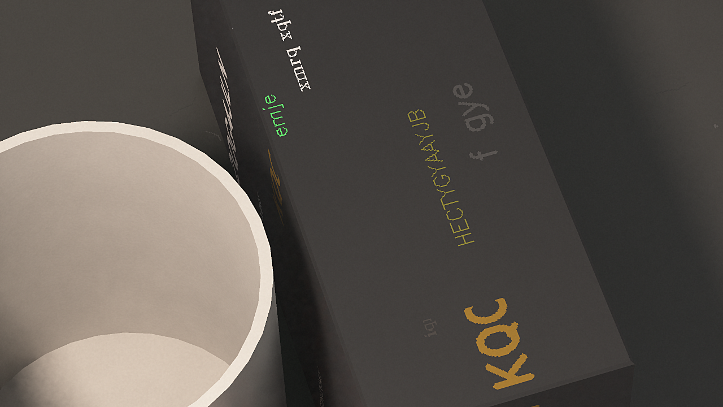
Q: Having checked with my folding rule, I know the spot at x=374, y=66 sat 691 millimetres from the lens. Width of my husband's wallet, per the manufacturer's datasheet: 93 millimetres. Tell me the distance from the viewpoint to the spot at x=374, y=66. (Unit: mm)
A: 691 mm
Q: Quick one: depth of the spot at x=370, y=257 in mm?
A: 664 mm
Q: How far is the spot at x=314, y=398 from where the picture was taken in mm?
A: 741 mm
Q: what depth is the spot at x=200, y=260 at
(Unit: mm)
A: 708 mm
